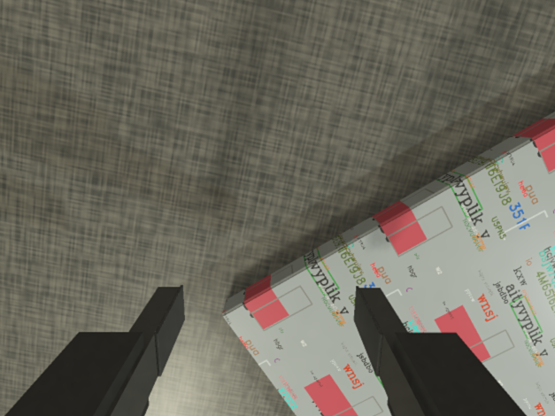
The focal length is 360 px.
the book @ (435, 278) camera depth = 0.17 m.
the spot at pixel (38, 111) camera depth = 0.163 m.
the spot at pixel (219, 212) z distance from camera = 0.176 m.
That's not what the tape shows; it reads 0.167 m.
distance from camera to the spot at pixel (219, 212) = 0.167 m.
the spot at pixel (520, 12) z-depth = 0.147 m.
